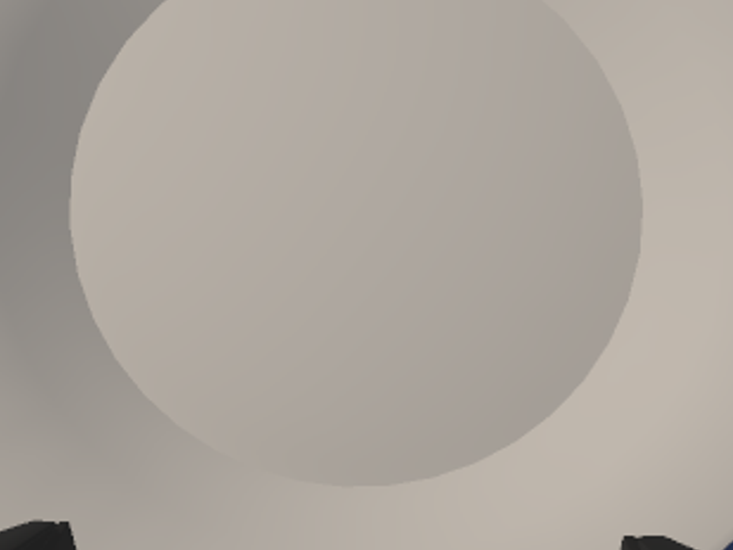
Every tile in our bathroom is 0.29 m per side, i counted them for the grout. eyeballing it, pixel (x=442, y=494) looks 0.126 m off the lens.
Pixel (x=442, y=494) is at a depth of 0.143 m.
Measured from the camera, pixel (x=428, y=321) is 0.133 m away.
